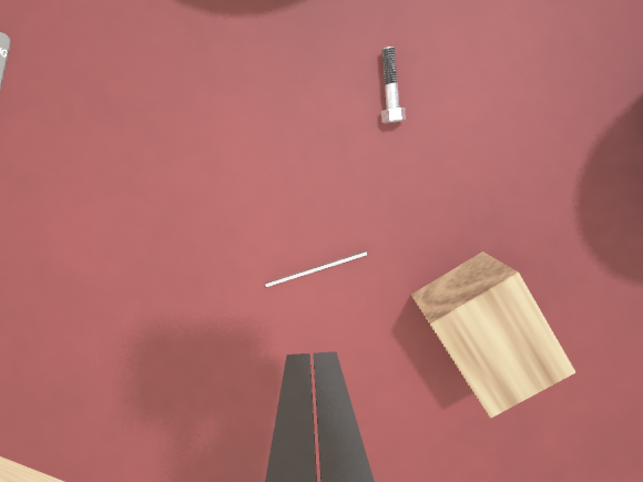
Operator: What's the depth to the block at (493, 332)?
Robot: 179 millimeters
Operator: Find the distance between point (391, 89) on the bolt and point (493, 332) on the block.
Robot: 114 millimeters
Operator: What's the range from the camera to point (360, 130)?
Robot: 203 millimeters
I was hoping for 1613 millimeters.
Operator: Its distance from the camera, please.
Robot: 203 millimeters
